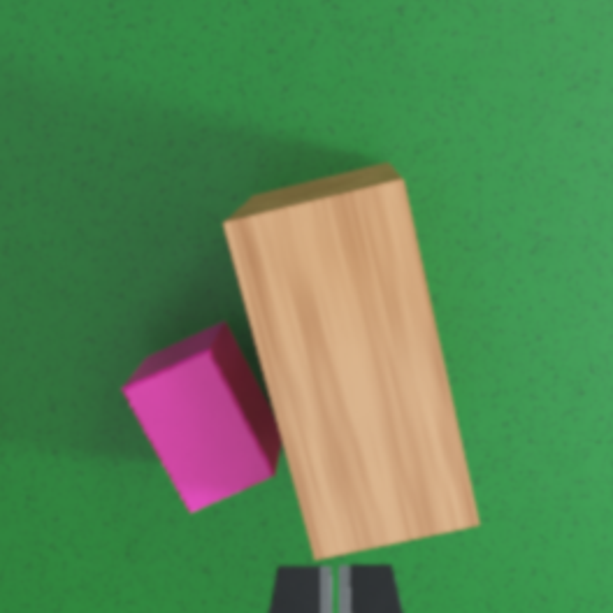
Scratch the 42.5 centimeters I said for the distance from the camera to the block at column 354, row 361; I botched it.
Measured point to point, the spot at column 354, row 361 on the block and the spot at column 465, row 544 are 12.7 centimeters apart.
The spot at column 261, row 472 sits 27.8 centimeters from the camera.
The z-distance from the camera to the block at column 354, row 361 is 23.1 centimeters.
